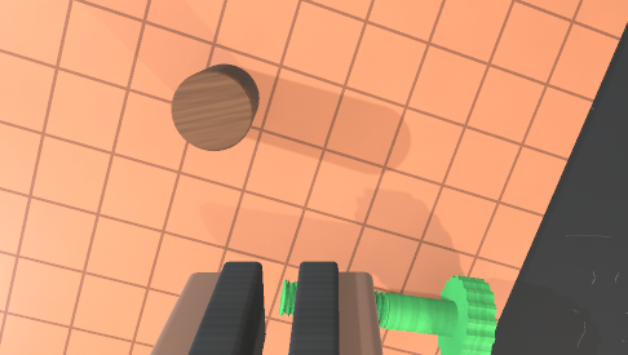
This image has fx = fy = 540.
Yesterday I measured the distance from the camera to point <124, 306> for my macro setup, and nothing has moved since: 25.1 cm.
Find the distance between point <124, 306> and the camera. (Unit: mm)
251 millimeters

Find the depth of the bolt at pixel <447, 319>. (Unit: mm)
231 millimeters

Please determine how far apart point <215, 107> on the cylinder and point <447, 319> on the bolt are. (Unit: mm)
132 millimeters

